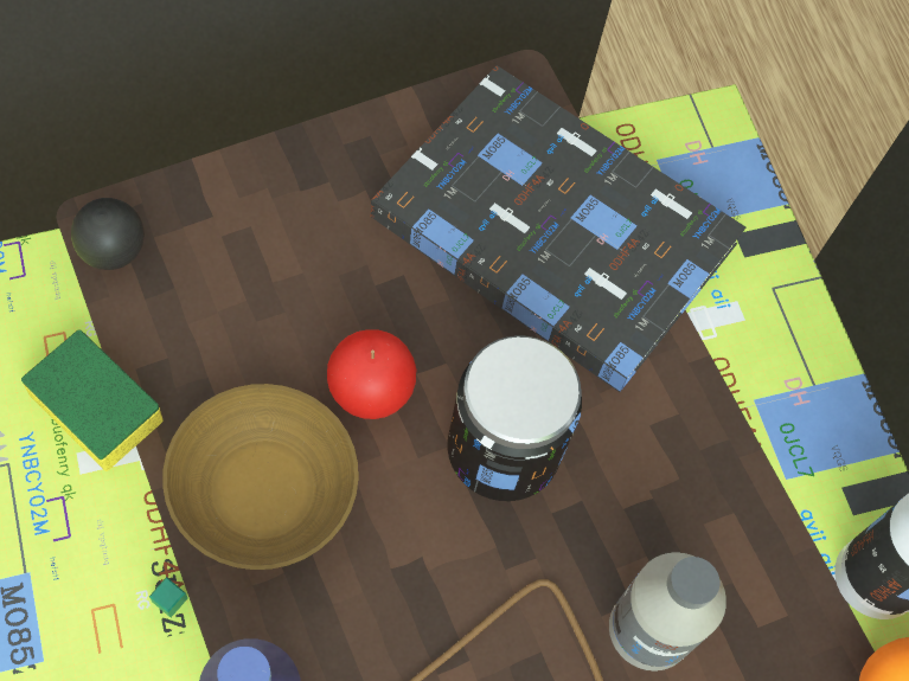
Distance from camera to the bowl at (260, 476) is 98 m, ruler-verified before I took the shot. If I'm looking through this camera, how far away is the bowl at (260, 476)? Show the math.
98 m can't be right, so I'll go by the picture.
Real size ≈ 14.0 cm
Opposite edges: (162, 476), (357, 476)
Size in the image = 357 - 162 = 195 px
Focal length ≈ 1360 px
Distance = focal length * real size / size in the image = 1360 * 14.0 / 195 = 97.6 cm
